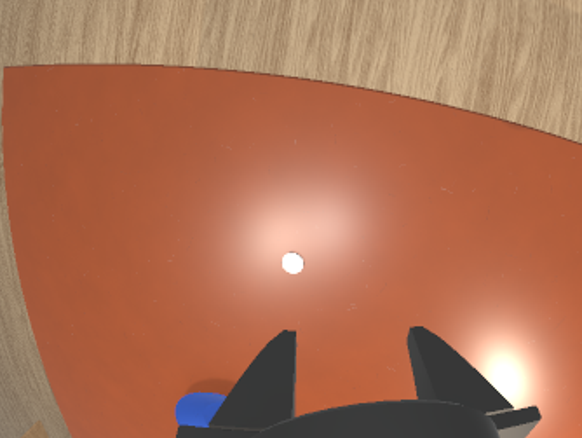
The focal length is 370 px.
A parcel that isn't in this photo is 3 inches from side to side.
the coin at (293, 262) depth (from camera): 15 inches
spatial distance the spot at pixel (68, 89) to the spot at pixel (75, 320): 14 inches
